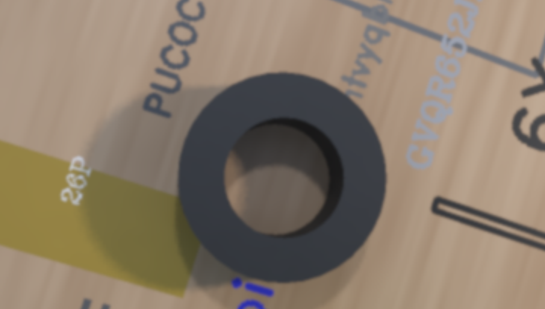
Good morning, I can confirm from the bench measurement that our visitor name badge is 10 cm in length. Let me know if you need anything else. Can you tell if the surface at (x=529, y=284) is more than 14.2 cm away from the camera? yes
